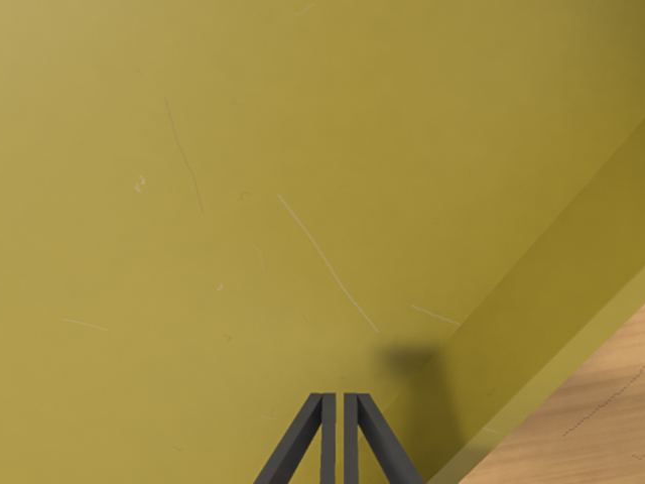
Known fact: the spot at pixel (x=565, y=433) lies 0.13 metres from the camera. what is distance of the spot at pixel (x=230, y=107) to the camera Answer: 0.096 metres
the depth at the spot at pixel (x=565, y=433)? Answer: 0.13 metres
